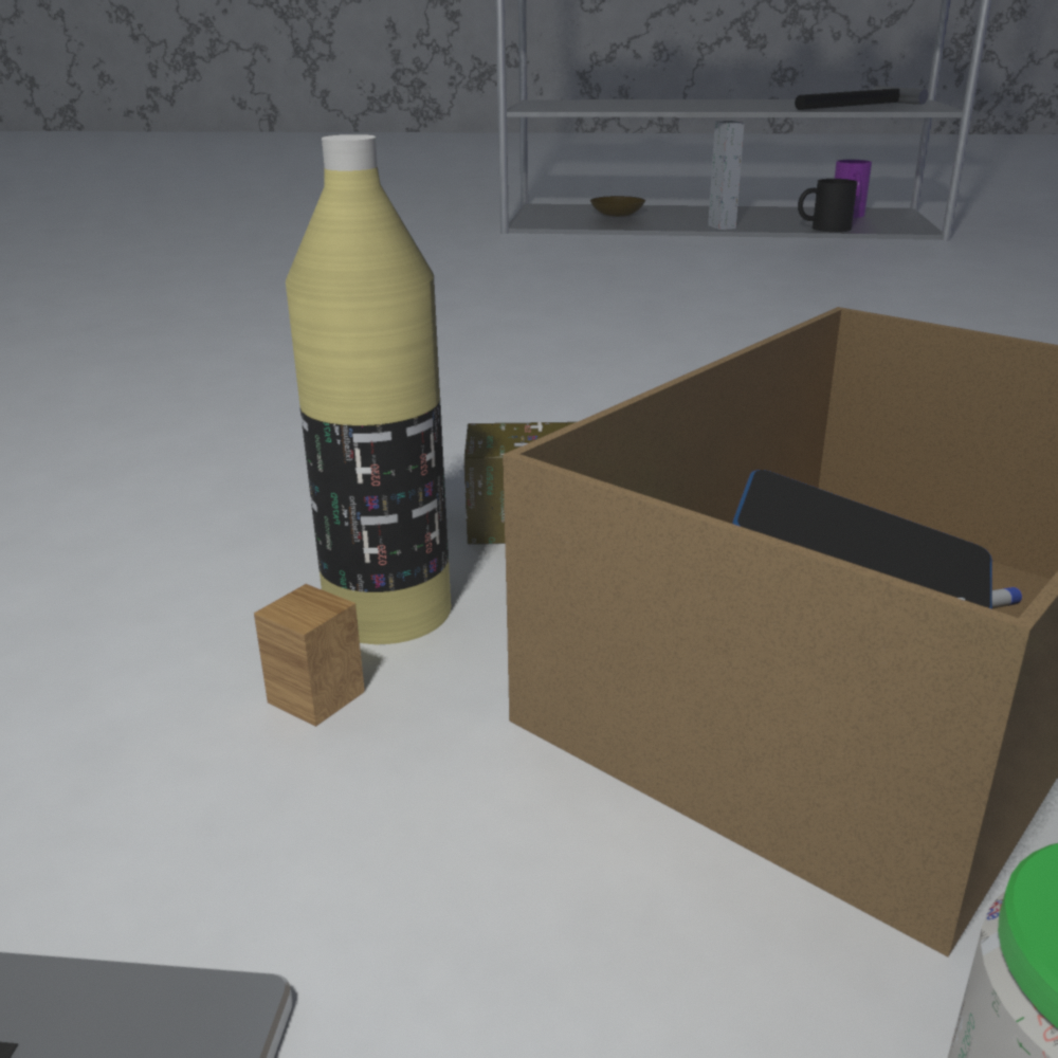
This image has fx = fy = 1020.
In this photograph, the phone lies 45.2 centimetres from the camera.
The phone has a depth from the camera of 45.2 centimetres.
